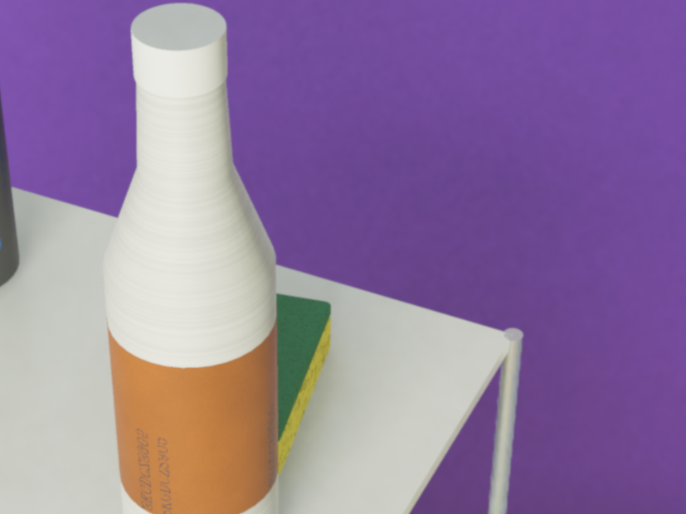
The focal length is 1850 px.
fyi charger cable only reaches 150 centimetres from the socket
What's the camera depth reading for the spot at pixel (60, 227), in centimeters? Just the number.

89

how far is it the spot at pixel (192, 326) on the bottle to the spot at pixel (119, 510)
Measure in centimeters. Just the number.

15

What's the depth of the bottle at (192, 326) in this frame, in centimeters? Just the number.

62

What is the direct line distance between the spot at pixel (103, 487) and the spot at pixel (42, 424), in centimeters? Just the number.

5

